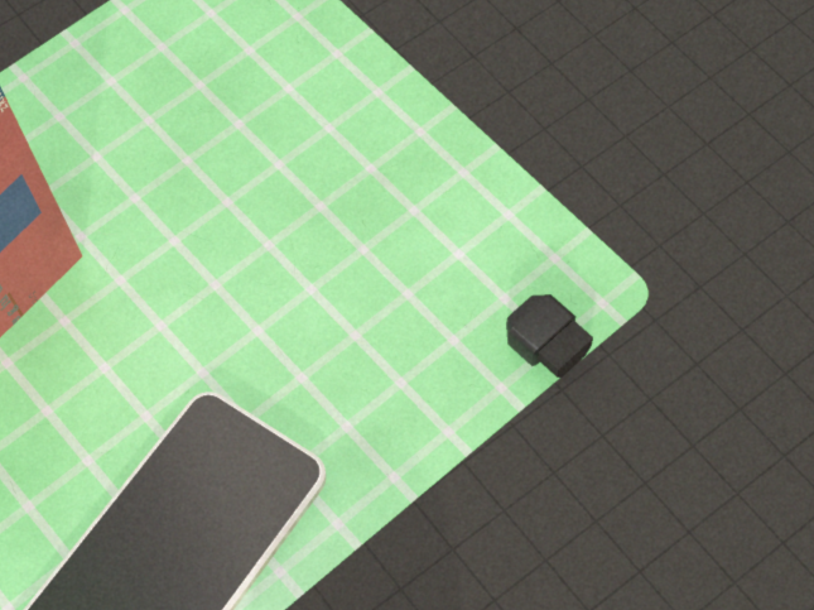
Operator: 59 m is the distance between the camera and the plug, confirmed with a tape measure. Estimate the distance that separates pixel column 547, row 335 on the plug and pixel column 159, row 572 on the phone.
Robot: about 18.6cm
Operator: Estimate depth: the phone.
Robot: about 55.6cm
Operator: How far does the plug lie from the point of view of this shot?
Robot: That 59 m doesn't fit this picture. I'd estimate 58.9cm.
